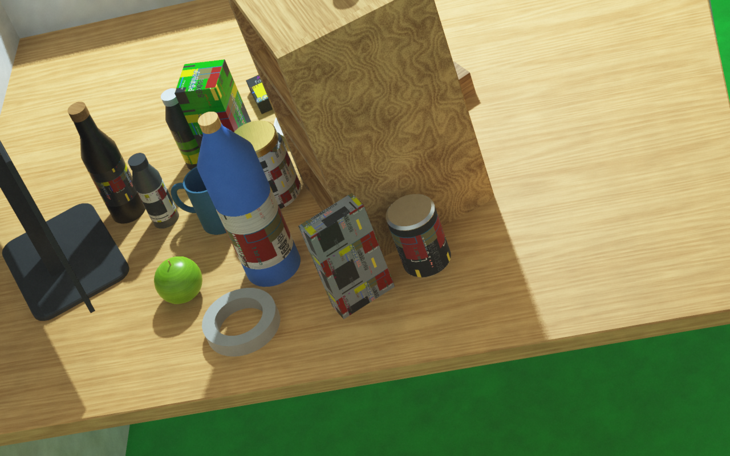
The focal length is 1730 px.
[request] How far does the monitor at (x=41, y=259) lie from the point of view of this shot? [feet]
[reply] About 9.1 ft
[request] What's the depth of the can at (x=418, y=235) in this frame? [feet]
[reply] About 8.2 ft
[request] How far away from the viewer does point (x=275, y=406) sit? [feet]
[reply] About 11.3 ft
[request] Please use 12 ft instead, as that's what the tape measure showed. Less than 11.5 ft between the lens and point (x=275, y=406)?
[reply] No
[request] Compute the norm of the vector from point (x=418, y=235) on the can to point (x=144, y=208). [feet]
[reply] About 2 ft
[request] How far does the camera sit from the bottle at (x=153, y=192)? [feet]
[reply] About 9.6 ft
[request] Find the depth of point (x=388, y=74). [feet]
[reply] About 8.5 ft
